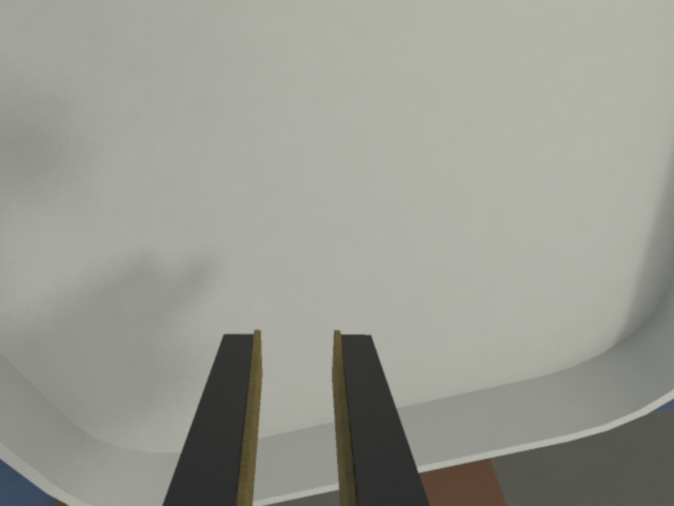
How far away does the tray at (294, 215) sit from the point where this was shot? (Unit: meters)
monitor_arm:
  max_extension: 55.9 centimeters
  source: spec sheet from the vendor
0.187
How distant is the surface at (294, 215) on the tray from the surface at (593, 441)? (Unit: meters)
2.481
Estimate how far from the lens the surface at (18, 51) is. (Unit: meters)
0.136
